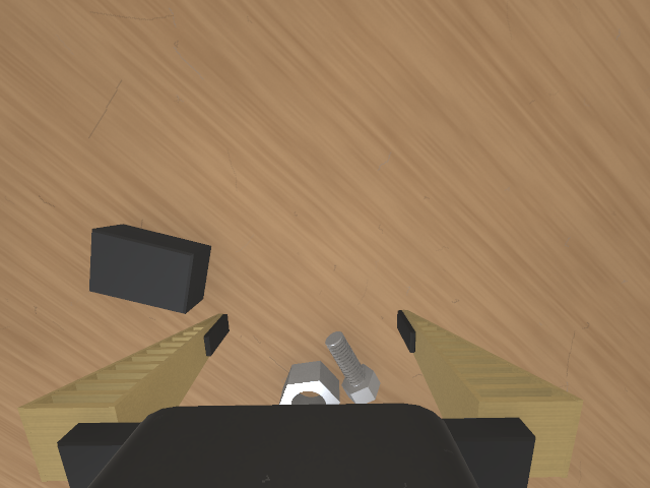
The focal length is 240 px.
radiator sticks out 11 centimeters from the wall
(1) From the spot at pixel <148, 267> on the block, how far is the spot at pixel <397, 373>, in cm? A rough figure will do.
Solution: 16 centimeters.
